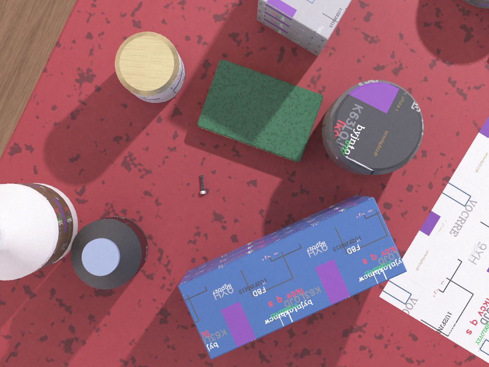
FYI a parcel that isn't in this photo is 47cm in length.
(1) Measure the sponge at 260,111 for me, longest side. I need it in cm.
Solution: 10cm
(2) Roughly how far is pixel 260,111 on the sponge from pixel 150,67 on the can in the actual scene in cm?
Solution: 14cm
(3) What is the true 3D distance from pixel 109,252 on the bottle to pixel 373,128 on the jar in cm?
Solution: 24cm
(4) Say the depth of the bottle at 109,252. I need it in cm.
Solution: 129cm
